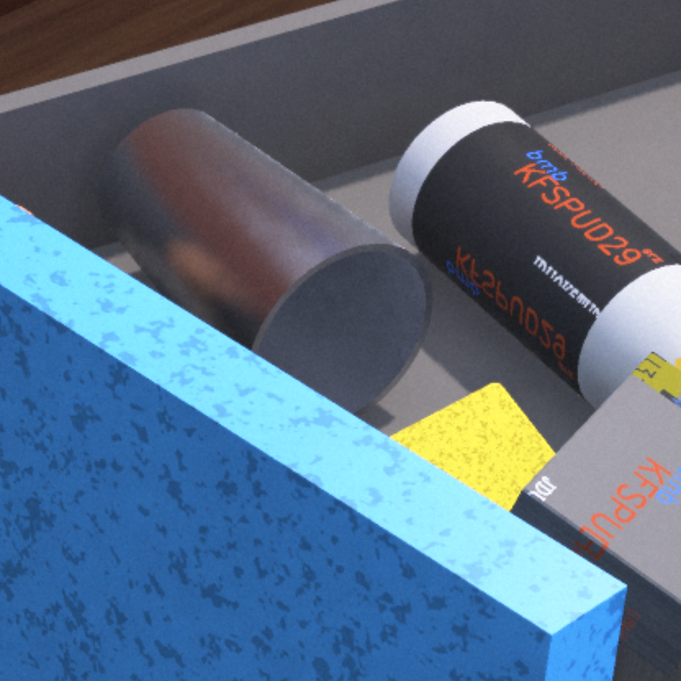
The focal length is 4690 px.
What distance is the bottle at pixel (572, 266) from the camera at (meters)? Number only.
1.643
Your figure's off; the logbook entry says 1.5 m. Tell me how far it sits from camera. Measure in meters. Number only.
1.5
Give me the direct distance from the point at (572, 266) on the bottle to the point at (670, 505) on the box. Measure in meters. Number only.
0.159
